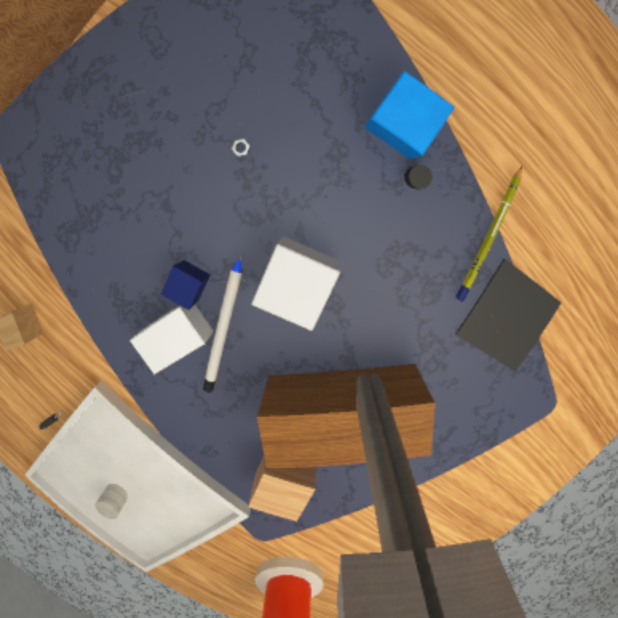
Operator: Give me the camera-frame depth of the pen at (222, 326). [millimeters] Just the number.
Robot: 334
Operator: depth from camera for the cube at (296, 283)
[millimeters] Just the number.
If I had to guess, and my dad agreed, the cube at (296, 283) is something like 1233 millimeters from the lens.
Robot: 281
